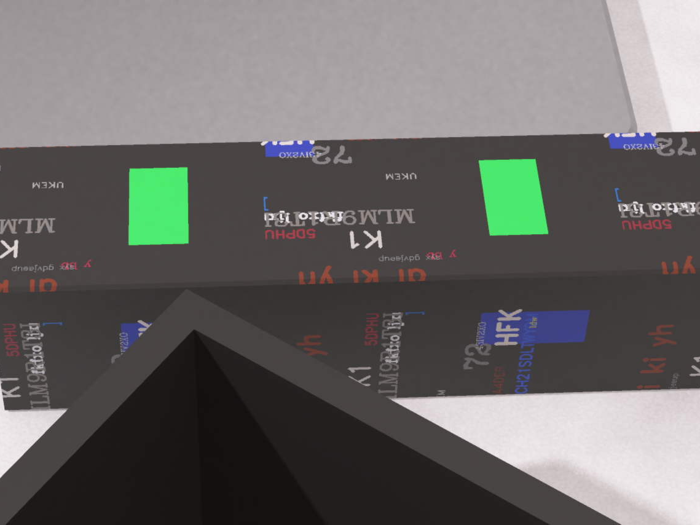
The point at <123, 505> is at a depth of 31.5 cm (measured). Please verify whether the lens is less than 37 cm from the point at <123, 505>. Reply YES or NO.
YES
